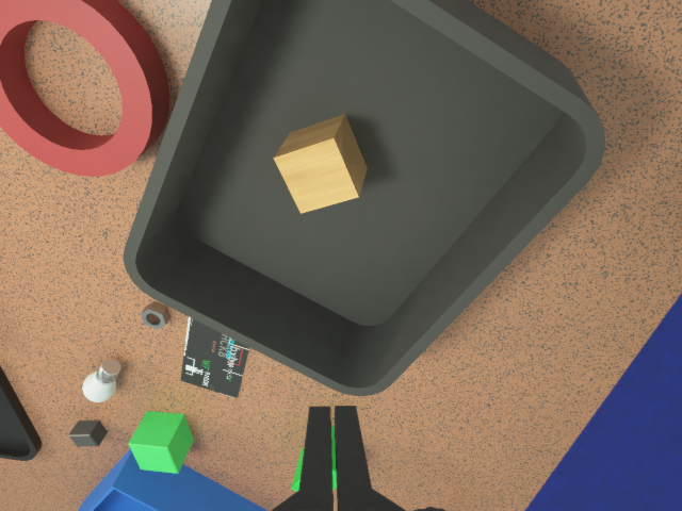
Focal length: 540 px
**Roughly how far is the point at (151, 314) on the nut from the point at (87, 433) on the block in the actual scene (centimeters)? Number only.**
18.2

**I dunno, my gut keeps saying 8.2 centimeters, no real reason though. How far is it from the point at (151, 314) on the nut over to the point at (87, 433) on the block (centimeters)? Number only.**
18.2

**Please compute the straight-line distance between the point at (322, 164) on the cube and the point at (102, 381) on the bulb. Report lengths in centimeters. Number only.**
31

